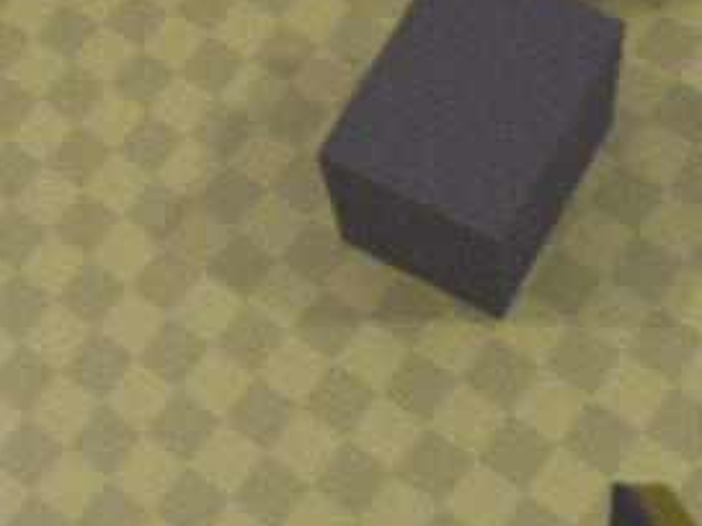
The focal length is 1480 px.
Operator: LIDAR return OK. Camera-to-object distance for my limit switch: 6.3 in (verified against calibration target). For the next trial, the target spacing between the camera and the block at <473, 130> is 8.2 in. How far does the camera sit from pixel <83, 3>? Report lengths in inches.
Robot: Looks like 12.1 in.
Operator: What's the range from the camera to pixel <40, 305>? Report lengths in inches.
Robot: That's 11.2 in.
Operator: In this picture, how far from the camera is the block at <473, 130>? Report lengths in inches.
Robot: Roughly 9.6 in.
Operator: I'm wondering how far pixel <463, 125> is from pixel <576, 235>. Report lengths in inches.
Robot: Roughly 1.8 in in a straight line.
